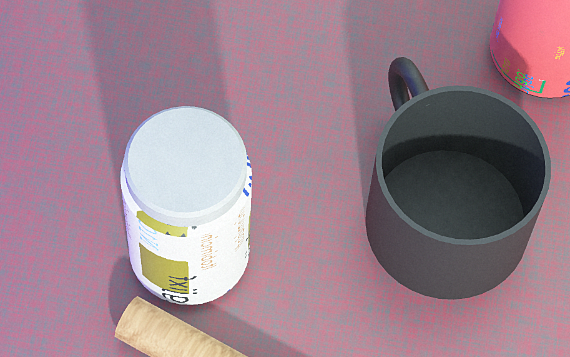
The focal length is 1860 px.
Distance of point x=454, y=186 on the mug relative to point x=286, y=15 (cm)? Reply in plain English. The segment joining point x=454, y=186 on the mug and point x=286, y=15 has a length of 14.4 cm.
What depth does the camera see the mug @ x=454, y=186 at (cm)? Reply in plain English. The z-distance from the camera to the mug @ x=454, y=186 is 103.7 cm.
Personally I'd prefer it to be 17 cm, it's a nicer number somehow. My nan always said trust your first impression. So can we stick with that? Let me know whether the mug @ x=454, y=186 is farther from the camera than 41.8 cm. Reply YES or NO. YES.
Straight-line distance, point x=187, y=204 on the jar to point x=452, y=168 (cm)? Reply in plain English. Point x=187, y=204 on the jar and point x=452, y=168 are 19.9 cm apart.
